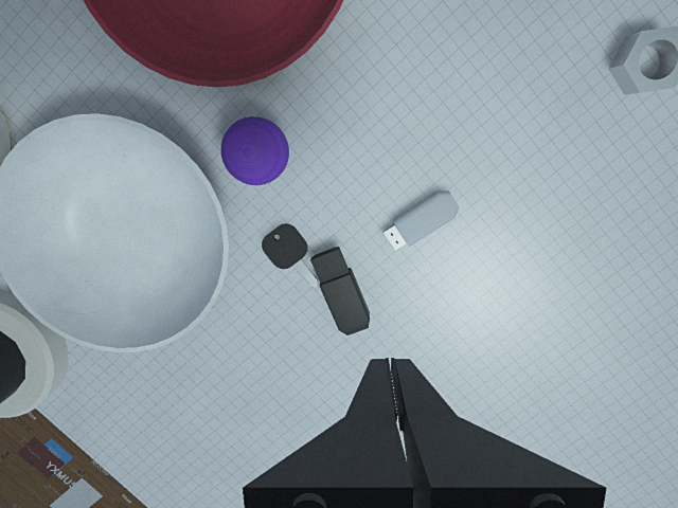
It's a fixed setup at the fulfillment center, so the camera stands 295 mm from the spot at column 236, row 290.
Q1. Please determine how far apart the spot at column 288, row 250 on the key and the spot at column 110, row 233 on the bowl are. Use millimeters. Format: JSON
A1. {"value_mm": 107}

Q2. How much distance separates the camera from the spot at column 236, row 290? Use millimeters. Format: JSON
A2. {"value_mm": 295}

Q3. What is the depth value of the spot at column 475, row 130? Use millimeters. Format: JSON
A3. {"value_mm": 265}

